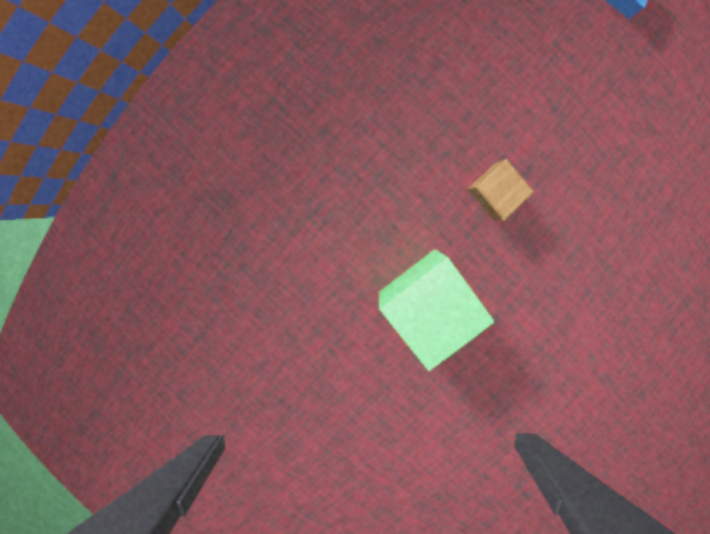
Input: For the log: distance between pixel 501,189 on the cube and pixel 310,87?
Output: approx. 0.132 meters
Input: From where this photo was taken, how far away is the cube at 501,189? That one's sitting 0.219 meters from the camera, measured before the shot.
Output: 0.219 meters
